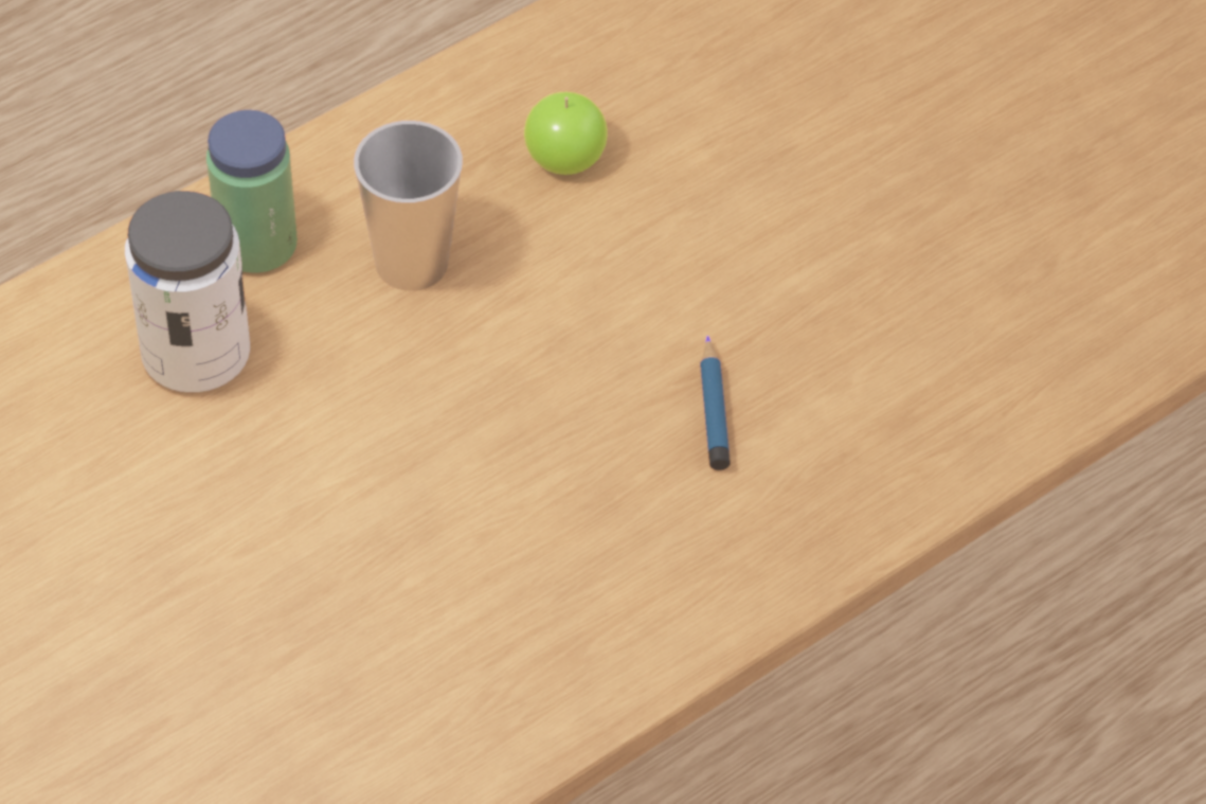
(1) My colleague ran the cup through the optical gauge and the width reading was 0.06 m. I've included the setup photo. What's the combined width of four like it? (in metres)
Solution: 0.24 m
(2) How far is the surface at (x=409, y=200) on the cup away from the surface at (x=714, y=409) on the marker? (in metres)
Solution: about 0.23 m
